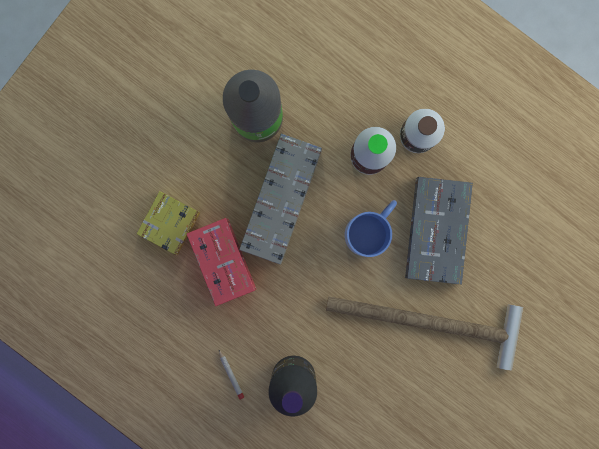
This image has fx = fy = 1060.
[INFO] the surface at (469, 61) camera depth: 1.85 m
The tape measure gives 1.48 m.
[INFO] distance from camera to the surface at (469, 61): 1.48 m
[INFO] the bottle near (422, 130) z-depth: 1.37 m
